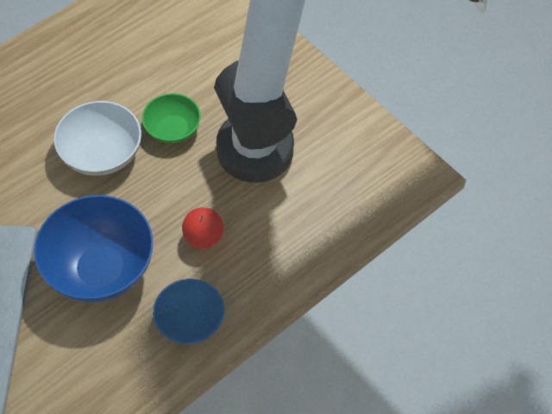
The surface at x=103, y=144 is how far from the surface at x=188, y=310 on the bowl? My estimate is 0.34 m.
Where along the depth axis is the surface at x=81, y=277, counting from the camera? I'd say 1.48 m.
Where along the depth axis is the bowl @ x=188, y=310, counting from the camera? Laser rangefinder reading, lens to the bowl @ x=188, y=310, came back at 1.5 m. That's 1.5 m.
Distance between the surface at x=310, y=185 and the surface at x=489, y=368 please Straight line: 0.93 m.
